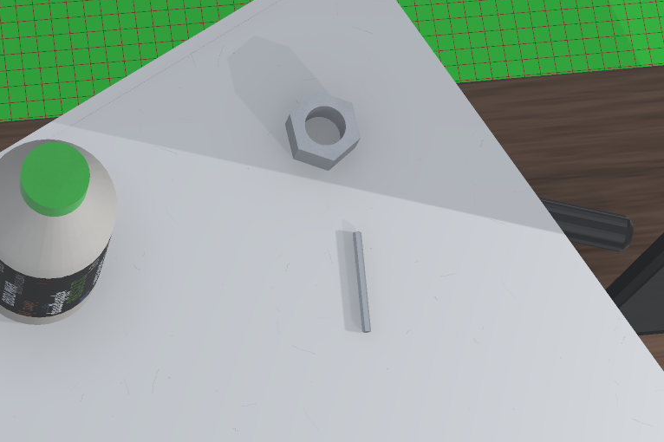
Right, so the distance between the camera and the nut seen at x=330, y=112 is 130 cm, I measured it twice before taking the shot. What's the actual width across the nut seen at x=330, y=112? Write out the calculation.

Depth ≈ 130.0 cm (your figure)
Edges: (287, 118), (357, 142)
Apparent size = √((357 - 287)² + (142 - 118)²) = 74 px
Focal length ≈ 2620 px
Actual size = depth · apparent size / focal length = 130.0 · 74 / 2620 = 3.7 cm
